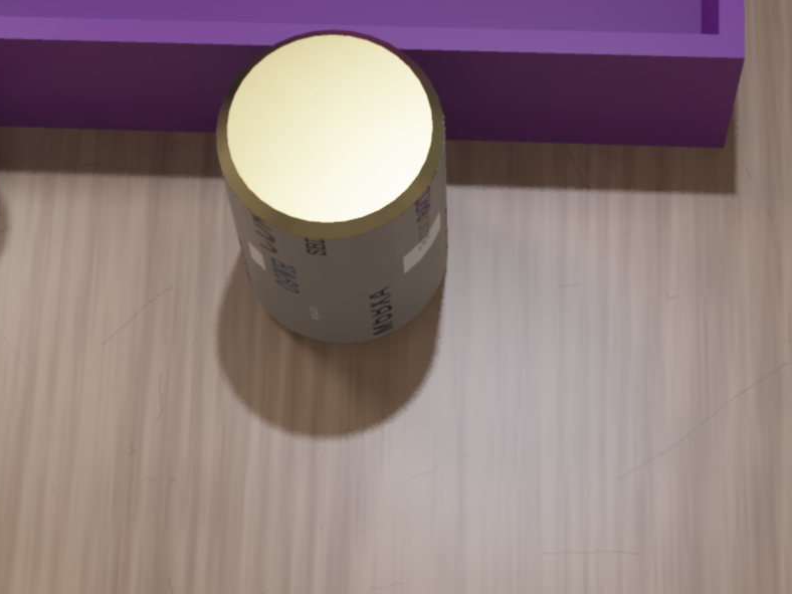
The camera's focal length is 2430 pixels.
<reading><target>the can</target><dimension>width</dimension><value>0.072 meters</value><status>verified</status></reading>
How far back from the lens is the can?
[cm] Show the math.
True size ≈ 7.2 cm, as given
Opposite edges: (232, 212), (445, 161)
Apparent size = √((445 - 232)² + (212 - 161)²) = 219 px
Distance from the camera = focal length × true size / apparent size = 2430 × 7.2 / 219 = 79.9 cm
